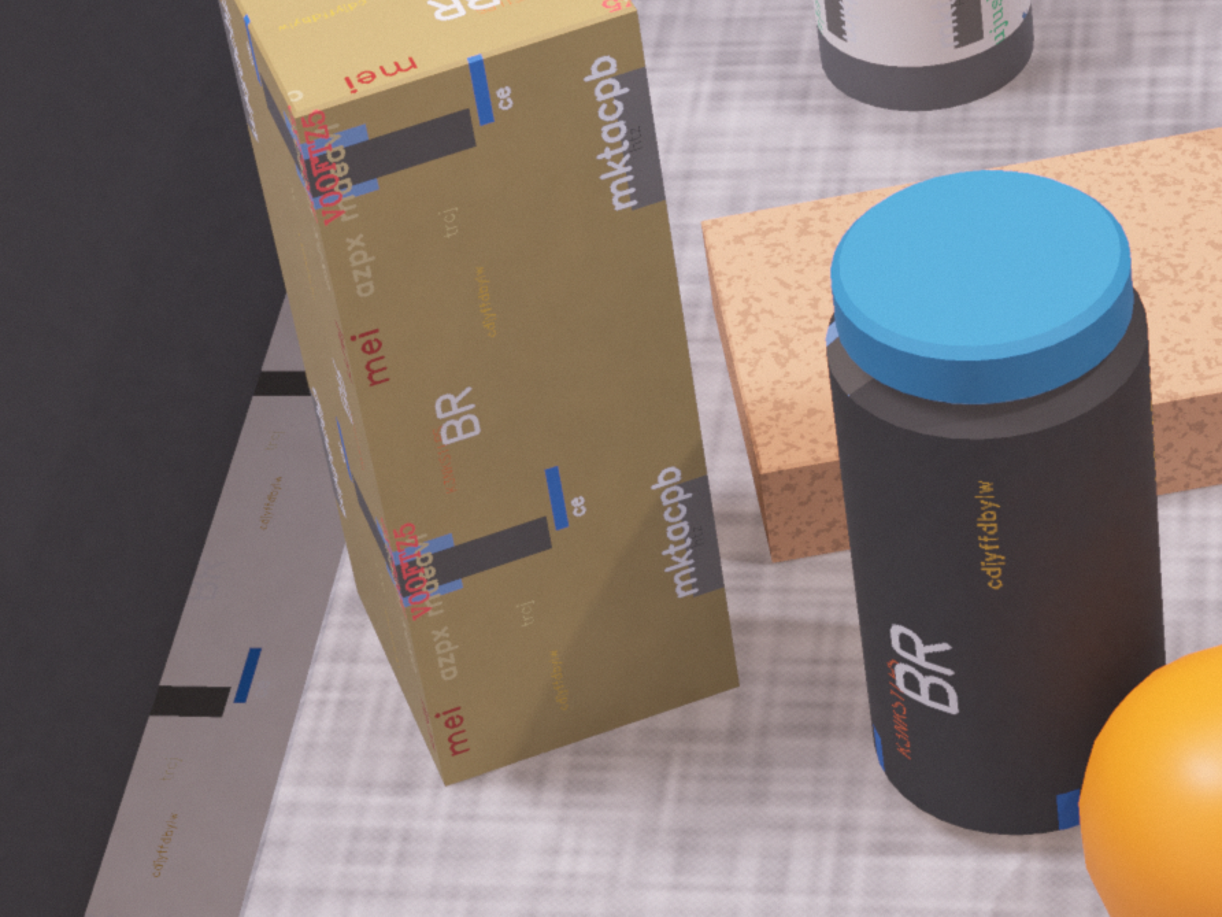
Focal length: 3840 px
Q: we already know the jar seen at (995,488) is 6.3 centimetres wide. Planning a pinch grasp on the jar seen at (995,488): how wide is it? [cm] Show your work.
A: Physical size ≈ 6.3 cm (given)
So the width is 6.3 cm.
